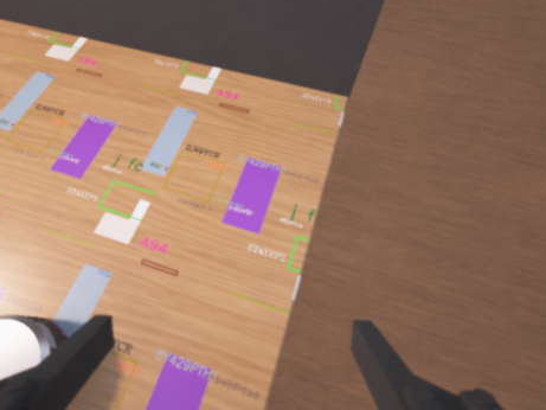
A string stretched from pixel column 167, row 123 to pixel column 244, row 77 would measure 12 cm.
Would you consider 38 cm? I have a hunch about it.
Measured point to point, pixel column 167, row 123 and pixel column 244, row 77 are 12 cm apart.
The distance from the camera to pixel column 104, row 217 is 28 cm.
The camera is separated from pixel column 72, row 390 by 8 cm.
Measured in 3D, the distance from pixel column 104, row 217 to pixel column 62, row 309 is 9 cm.
